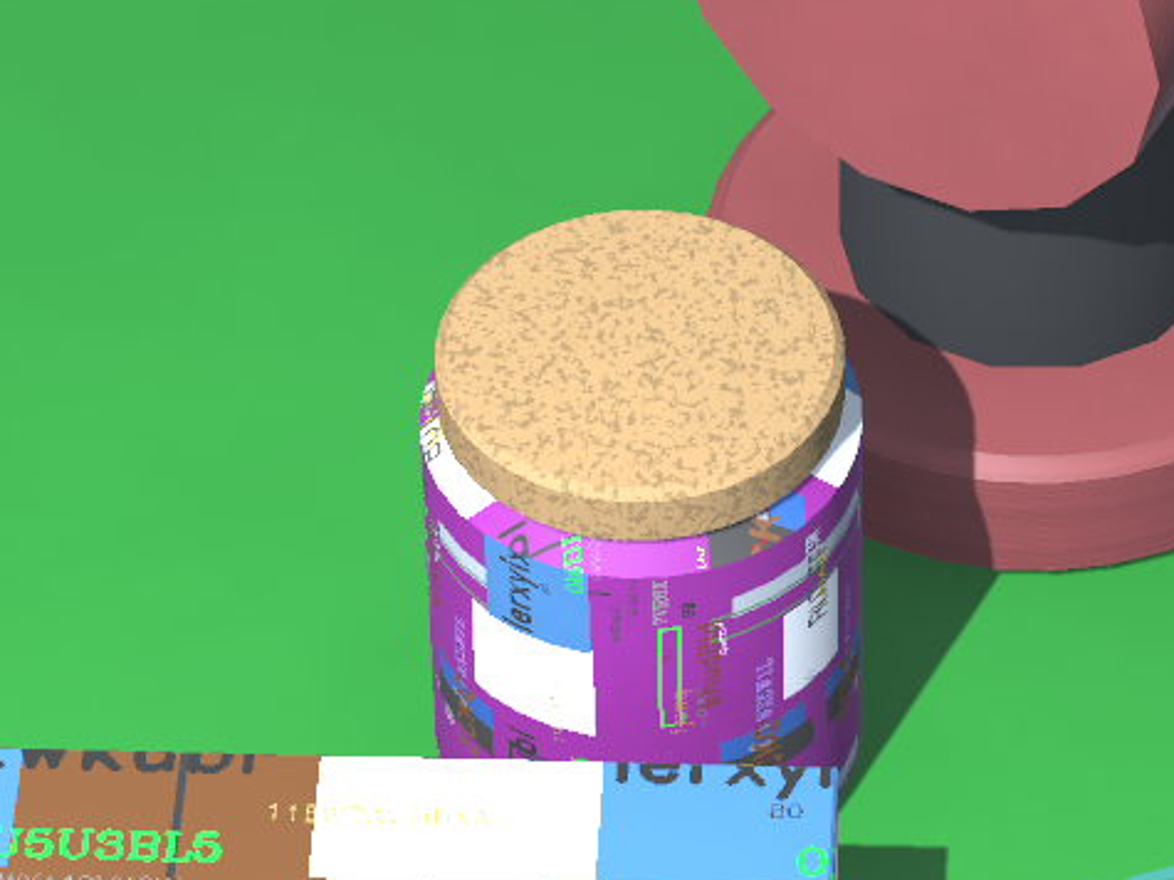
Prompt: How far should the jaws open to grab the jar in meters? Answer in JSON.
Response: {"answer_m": 0.09}

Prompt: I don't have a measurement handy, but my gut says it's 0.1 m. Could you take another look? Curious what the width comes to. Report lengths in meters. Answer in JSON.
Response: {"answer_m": 0.09}

